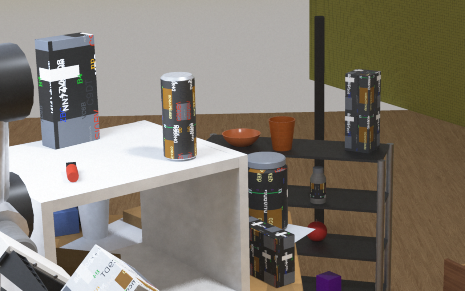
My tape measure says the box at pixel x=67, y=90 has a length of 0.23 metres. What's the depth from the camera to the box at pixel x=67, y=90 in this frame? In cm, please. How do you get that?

Physical size = 23.0 cm (your figure)
Edge pixels: (64, 35), (72, 145)
Apparent size = sqrt((72 - 64)^2 + (145 - 35)^2) = 110 px
Focal length: about 1000 px
Distance = focal length * physical size / apparent size = 1000 * 23.0 / 110 = 209.1 cm
